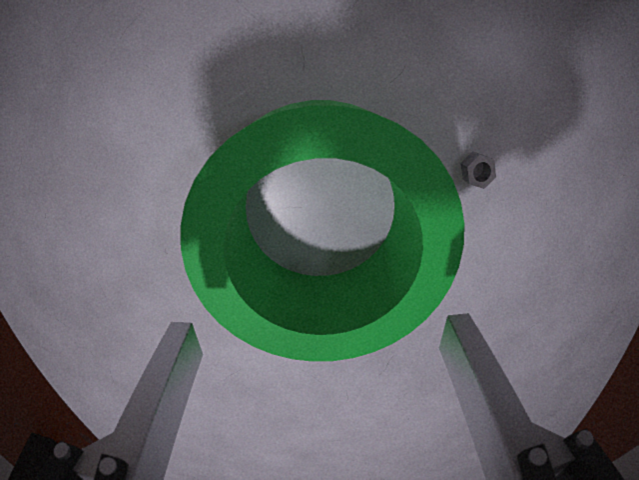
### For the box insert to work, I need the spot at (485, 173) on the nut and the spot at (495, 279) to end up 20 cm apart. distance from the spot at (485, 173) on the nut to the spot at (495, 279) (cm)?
roughly 7 cm

